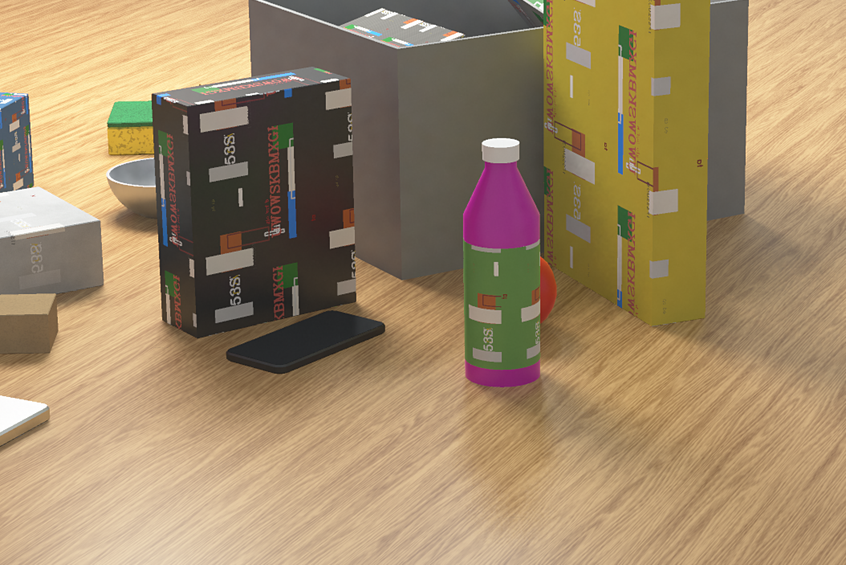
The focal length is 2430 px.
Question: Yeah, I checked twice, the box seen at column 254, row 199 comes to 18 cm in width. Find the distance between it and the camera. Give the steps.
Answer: Real size: about 18.0 cm, as given
Endpoints: (156, 207), (353, 197)
Apparent size = sqrt((353 - 156)^2 + (207 - 197)^2) = 197 px
Distance from the camera = focal length * real size / apparent size = 2430 * 18.0 / 197 = 222.0 cm
